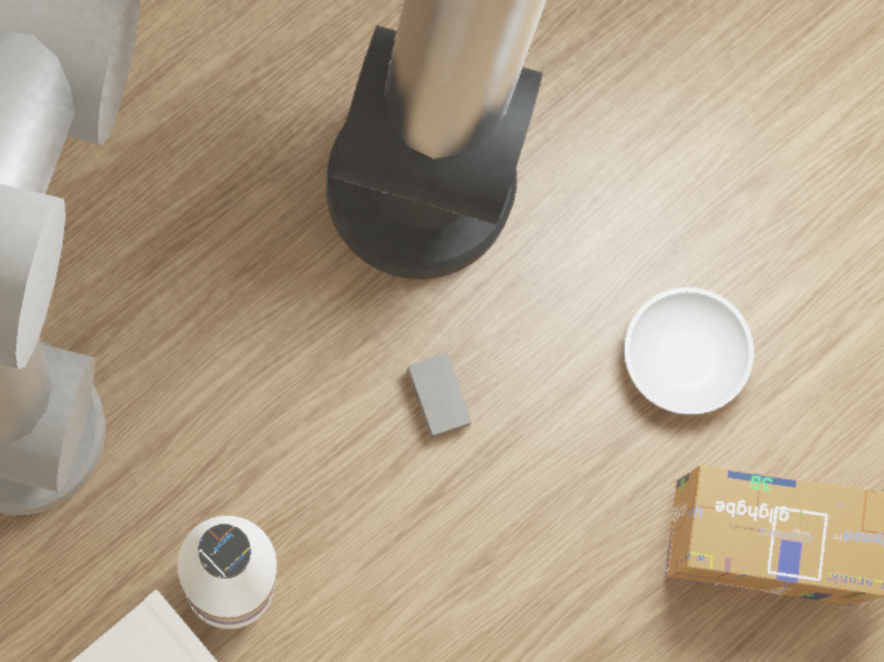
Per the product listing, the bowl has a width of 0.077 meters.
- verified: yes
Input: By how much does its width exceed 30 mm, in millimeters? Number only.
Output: 47
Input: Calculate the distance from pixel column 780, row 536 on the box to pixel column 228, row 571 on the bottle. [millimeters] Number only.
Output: 350
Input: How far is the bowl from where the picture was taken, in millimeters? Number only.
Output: 1313
